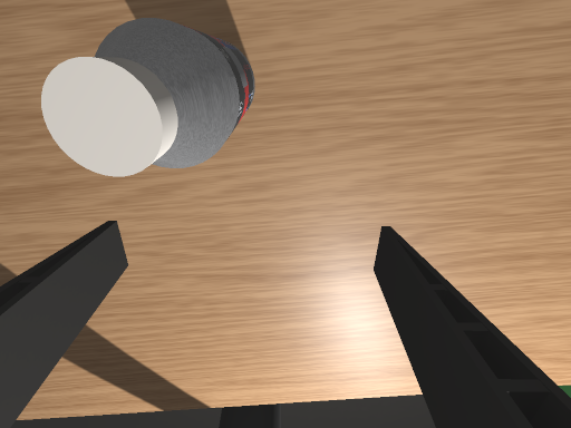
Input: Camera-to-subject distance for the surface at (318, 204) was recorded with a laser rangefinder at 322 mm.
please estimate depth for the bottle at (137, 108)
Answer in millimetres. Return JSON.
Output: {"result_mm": 96}
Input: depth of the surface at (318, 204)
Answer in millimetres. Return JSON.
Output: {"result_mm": 322}
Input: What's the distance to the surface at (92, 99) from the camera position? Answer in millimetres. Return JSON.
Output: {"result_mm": 94}
